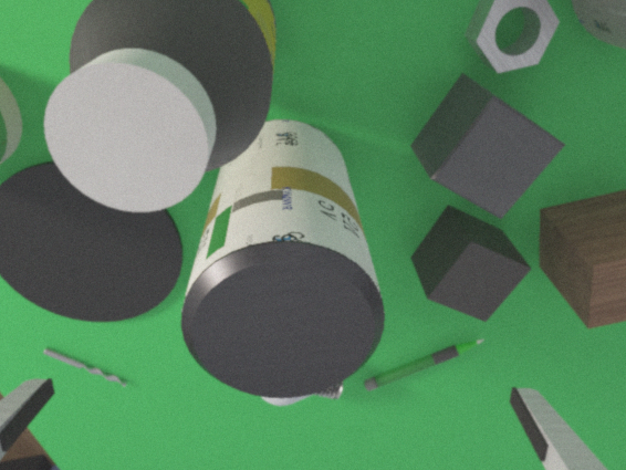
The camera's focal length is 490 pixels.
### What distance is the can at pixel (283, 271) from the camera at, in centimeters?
14.3 centimetres

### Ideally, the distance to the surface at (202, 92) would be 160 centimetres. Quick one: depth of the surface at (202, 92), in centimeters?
10.1 centimetres

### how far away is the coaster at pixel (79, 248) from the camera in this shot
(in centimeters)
27.1 centimetres

